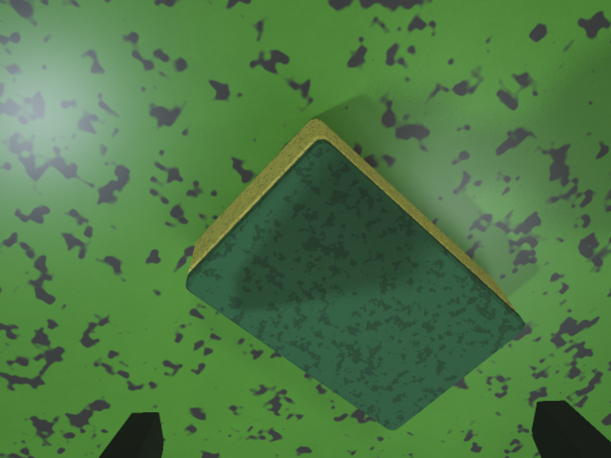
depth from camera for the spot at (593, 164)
18.7 cm
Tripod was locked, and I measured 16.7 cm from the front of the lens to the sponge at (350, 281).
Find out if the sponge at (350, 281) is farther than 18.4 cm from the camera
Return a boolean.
false
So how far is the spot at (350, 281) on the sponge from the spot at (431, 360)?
4.2 cm
